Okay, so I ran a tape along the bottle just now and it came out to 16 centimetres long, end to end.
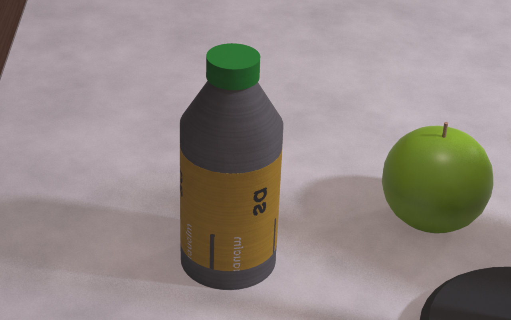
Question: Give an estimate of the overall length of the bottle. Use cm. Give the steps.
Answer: Actual size: about 16.0 cm (as stated)
So the length is 16.0 cm.
